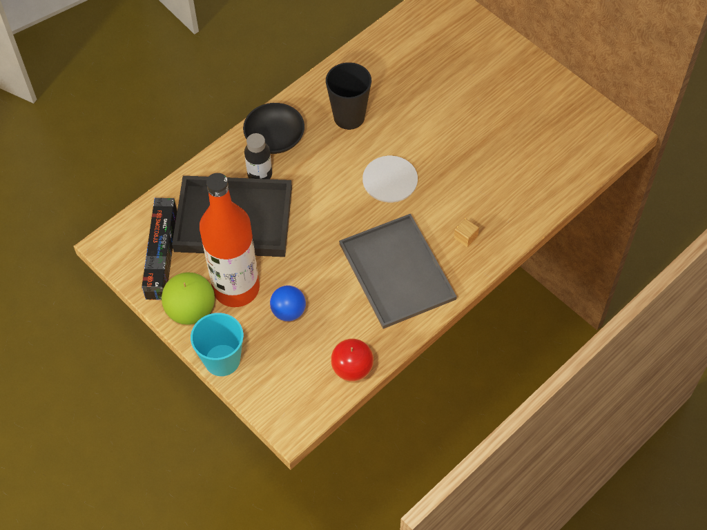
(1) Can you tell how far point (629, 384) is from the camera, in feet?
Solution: 6.6 ft
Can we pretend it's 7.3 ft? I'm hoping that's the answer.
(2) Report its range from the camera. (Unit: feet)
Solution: 6.6 ft
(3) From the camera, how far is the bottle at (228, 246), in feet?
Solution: 6 ft
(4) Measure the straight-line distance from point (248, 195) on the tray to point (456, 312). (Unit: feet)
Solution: 1.3 ft
